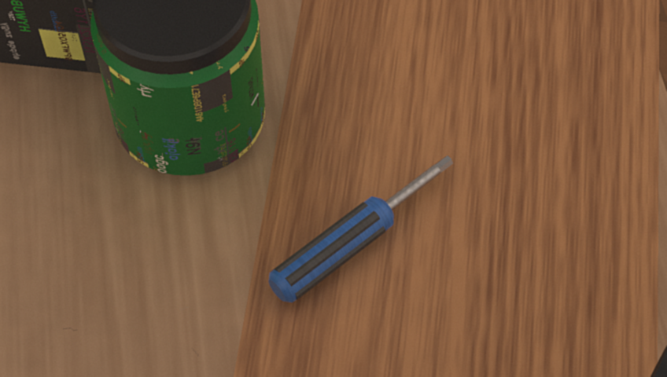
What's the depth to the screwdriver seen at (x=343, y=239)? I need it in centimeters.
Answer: 71.5 cm
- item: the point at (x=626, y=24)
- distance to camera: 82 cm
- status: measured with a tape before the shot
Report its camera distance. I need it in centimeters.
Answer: 82 cm
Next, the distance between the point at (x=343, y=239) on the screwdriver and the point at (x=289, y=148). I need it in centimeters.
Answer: 8.2 cm
